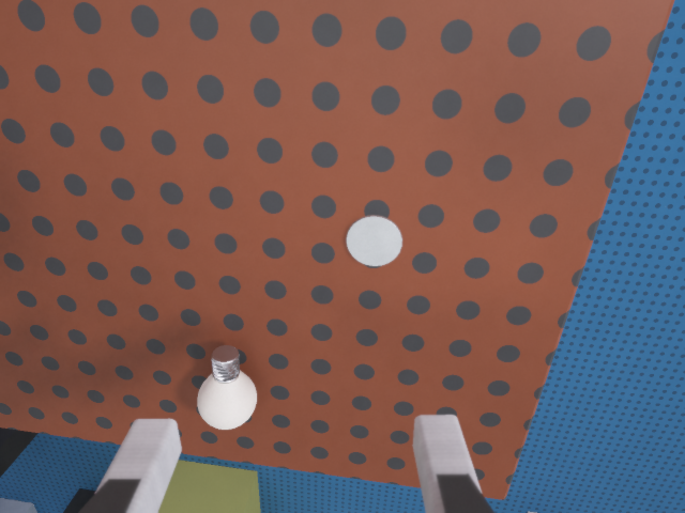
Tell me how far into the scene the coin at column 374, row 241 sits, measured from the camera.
In camera coordinates, the coin at column 374, row 241 has a depth of 8.2 inches.
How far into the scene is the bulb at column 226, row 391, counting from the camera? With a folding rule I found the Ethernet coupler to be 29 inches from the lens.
The depth of the bulb at column 226, row 391 is 9.3 inches.
